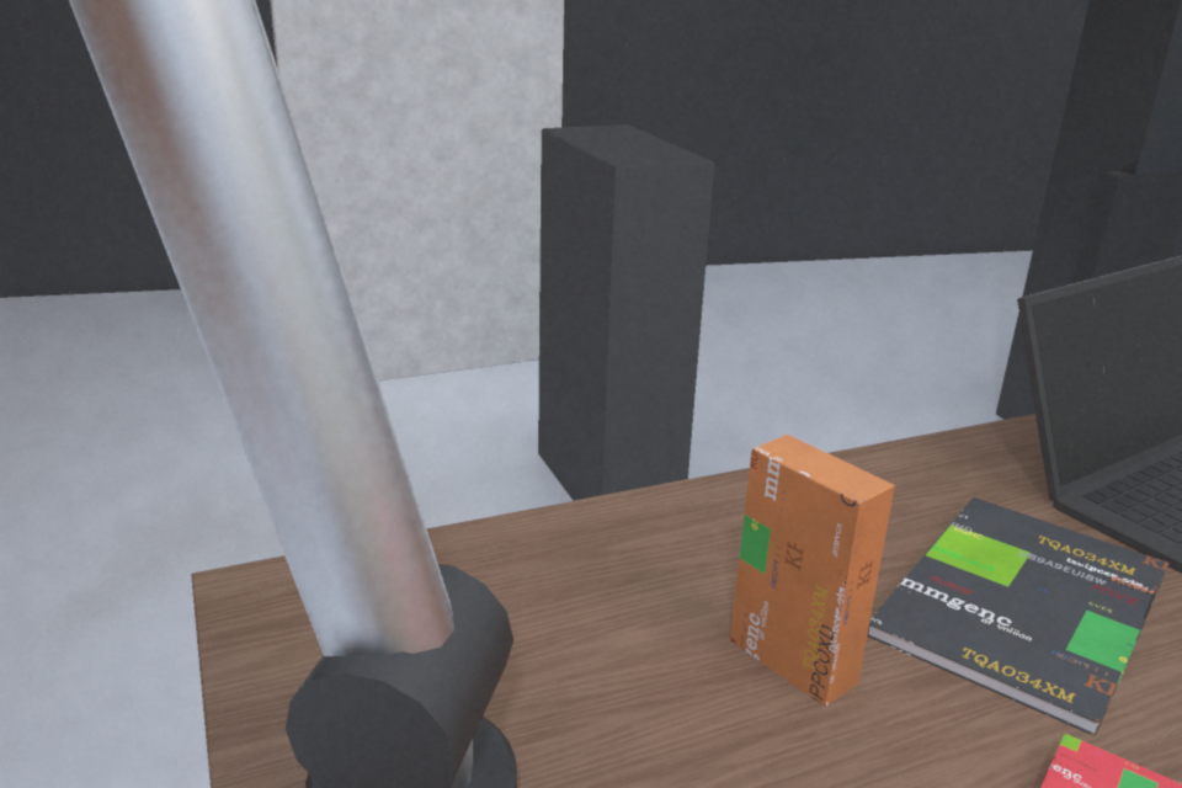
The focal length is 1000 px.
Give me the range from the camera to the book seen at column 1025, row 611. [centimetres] about 77.6 centimetres
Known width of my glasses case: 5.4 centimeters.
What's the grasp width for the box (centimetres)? about 9.7 centimetres
